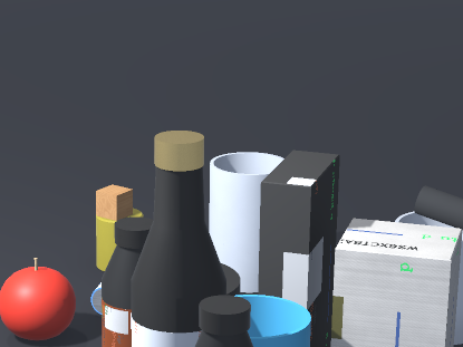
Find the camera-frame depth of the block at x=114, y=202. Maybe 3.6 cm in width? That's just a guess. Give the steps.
Actual span ≈ 3.2 cm
Opposite edges: (96, 202), (132, 202)
Span in the image = 132 - 96 = 36 px
Focal length ≈ 1480 px
Depth = focal length · actual span / span in the image = 1480 · 3.2 / 36 = 131.6 cm
